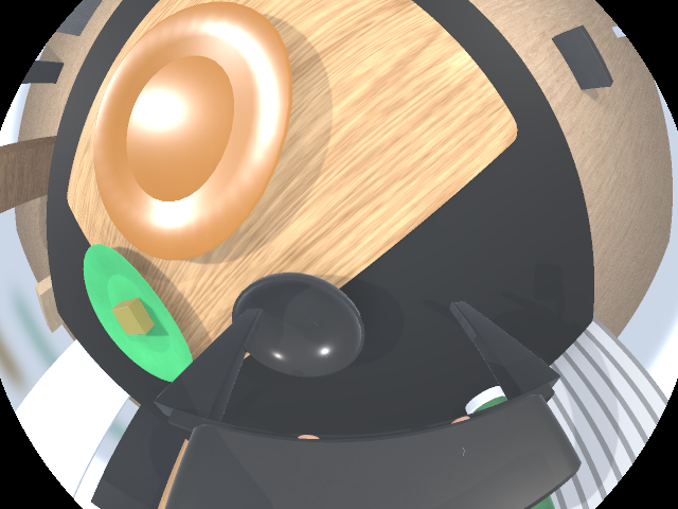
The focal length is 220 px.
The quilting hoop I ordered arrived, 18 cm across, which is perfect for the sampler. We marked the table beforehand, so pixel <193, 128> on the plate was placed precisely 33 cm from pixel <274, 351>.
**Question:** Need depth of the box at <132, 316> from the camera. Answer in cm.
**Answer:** 28.9 cm

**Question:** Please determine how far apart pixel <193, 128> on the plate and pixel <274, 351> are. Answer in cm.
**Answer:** 33 cm

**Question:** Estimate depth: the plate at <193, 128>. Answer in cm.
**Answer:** 20.8 cm

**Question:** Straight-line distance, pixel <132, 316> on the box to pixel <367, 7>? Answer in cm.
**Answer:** 61.3 cm

